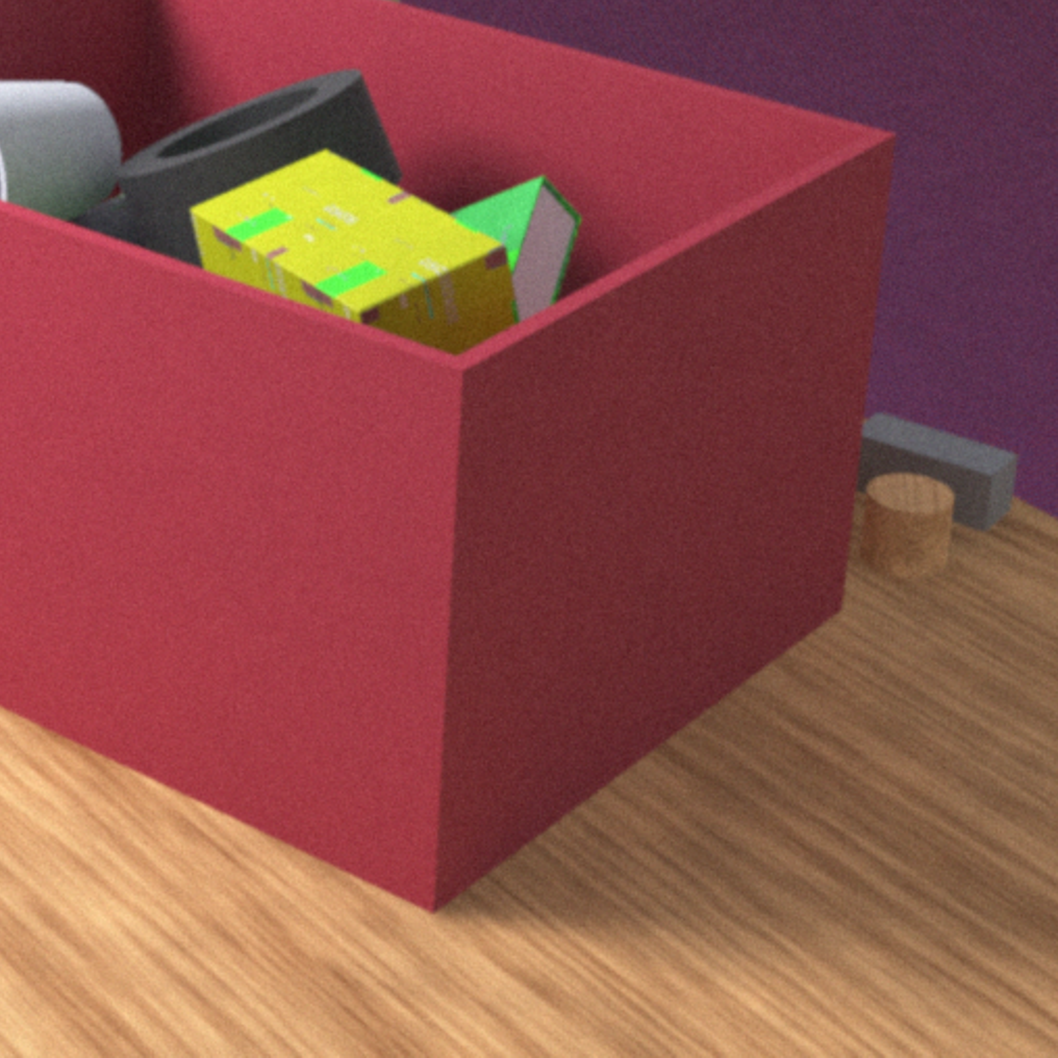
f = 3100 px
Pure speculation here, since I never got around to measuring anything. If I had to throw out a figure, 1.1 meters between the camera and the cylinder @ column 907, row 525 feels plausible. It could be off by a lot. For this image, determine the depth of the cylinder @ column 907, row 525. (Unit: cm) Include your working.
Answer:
True span ≈ 3.5 cm
Opposite edges: (865, 520), (948, 530)
Span in pixels = √((948 - 865)² + (530 - 520)²) = 84 px
Depth = focal length · true span / span in pixels = 3100 · 3.5 / 84 = 129.2 cm
